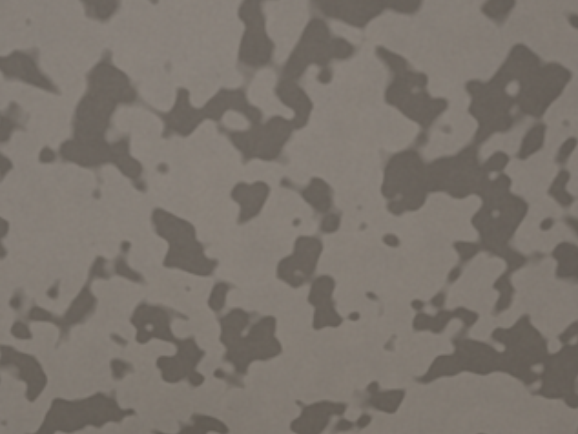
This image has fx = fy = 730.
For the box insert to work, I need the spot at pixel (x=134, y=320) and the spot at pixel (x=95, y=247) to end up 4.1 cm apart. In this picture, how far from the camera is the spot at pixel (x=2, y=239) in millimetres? 94 mm
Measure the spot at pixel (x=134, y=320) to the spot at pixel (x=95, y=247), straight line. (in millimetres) 11 mm
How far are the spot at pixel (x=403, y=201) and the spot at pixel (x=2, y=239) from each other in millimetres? 52 mm
